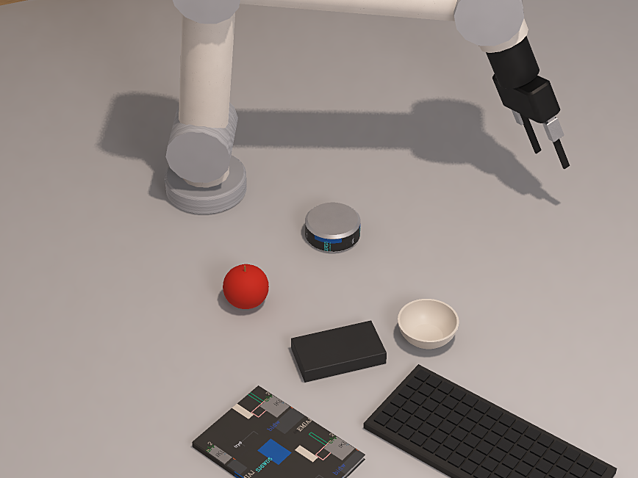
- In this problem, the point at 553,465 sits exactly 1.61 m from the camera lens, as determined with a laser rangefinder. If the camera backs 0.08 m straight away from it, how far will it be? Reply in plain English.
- That comes to 1.69 m.
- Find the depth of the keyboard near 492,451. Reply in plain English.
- The depth is 1.62 m.
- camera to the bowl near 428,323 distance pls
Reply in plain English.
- 1.82 m.
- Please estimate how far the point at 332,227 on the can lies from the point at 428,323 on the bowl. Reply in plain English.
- I get 0.23 m.
